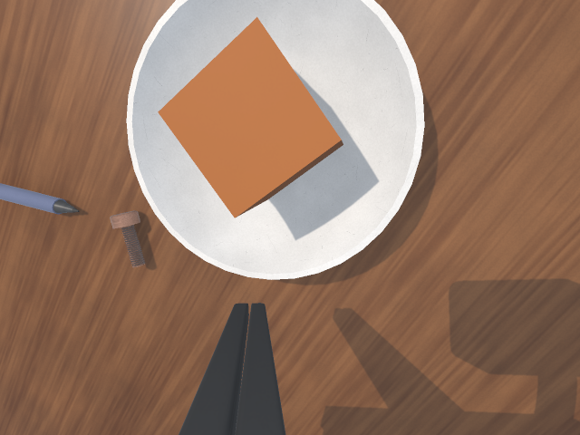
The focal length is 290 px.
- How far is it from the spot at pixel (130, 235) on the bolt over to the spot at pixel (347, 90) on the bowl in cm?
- 14.8 centimeters
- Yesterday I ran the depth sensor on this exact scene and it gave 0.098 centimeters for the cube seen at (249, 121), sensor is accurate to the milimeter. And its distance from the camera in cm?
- 0.098 centimeters can't be right. It looks like about 10.5 centimeters.
